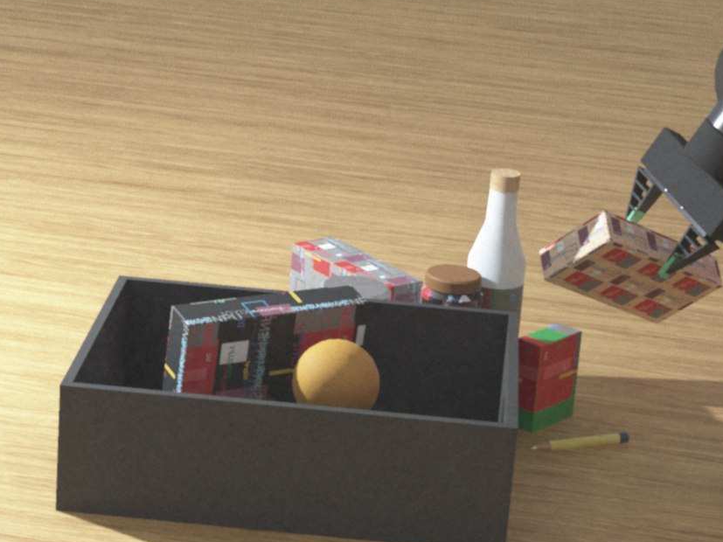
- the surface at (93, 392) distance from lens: 1.93m
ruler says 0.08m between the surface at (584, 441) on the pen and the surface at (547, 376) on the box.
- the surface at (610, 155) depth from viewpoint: 3.4m
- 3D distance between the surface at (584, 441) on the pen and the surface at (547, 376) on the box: 0.08m
